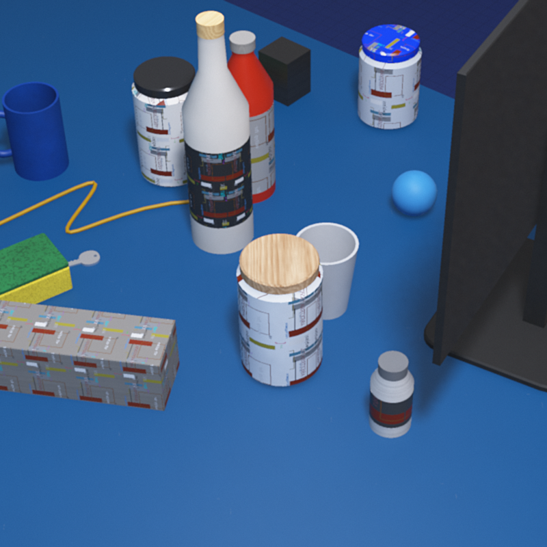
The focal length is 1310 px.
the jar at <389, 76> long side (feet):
0.4
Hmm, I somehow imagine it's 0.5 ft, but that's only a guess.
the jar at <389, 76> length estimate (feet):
0.4
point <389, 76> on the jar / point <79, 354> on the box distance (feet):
1.9
